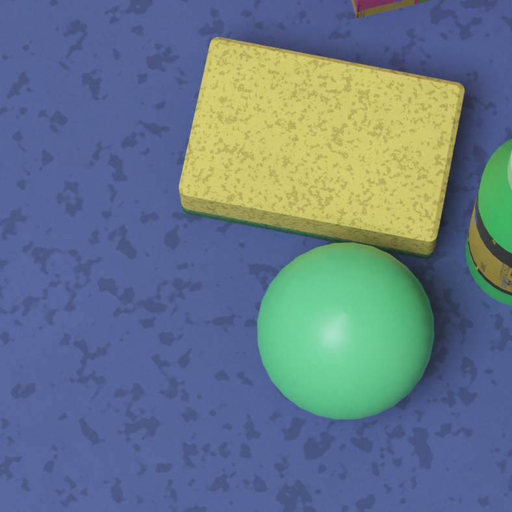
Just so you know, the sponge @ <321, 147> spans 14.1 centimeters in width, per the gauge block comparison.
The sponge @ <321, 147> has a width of 14.1 centimeters.
